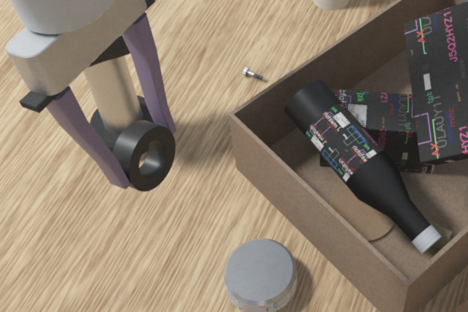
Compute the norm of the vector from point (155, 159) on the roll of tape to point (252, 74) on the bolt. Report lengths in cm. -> Around 47.3 cm.
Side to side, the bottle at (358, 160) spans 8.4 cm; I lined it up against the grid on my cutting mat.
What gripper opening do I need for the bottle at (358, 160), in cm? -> From what you told me, 8.4 cm.
